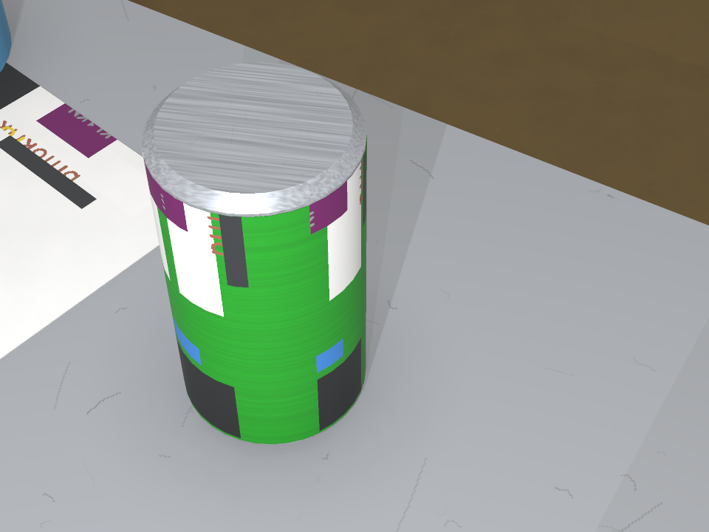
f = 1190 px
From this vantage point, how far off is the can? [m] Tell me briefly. The camera sees the can at a depth of 0.337 m.
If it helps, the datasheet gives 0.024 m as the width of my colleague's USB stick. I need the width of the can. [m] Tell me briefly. The can measures 0.063 m across.
